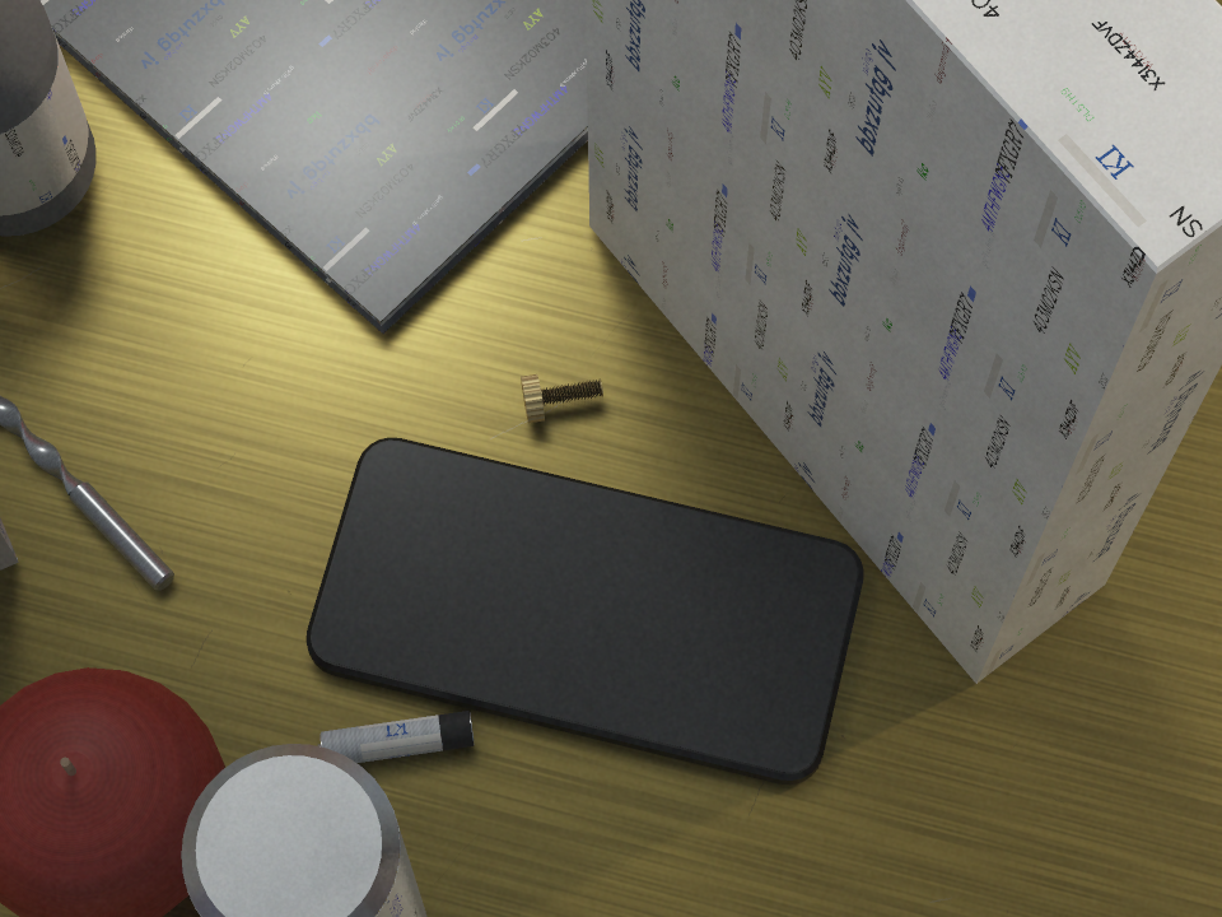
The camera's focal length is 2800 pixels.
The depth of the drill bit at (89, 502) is 0.841 m.
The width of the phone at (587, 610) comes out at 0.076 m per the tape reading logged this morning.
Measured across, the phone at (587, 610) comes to 0.076 m.
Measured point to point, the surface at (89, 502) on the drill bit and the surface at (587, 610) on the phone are 0.154 m apart.
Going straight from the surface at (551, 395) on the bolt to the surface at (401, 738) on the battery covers 0.116 m.
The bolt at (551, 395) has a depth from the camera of 0.856 m.
